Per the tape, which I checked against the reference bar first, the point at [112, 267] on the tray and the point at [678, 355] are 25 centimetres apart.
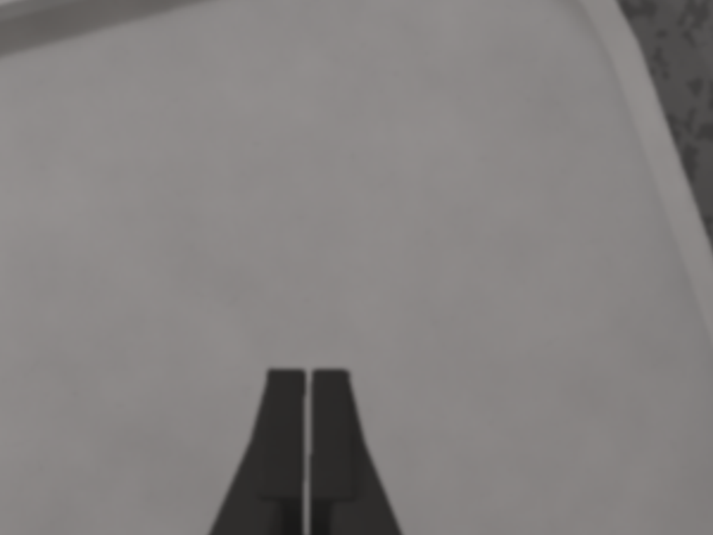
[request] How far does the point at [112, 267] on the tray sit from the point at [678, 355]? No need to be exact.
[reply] 25 centimetres.
